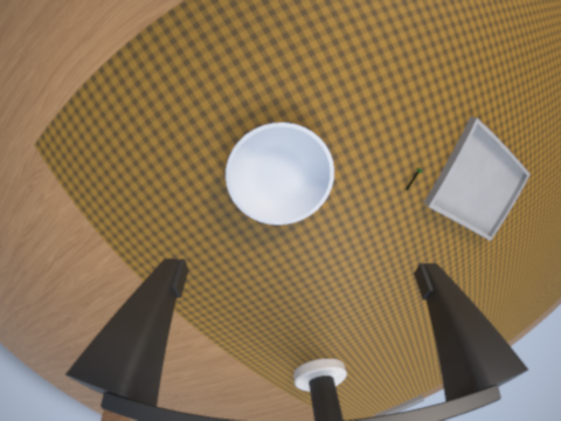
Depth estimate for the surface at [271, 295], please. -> ~307 millimetres
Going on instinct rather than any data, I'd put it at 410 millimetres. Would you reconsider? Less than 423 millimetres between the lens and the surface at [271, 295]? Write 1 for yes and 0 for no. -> 1
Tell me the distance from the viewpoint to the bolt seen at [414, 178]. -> ~245 millimetres
